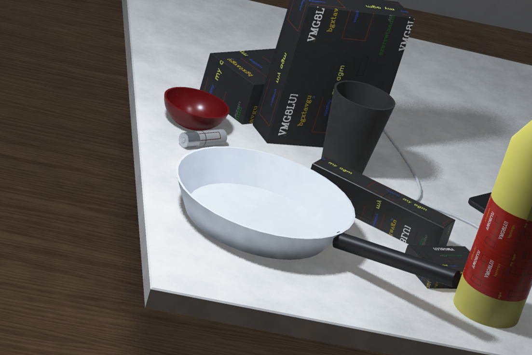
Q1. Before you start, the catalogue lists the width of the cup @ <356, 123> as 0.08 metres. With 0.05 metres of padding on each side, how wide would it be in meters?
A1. 0.18 metres

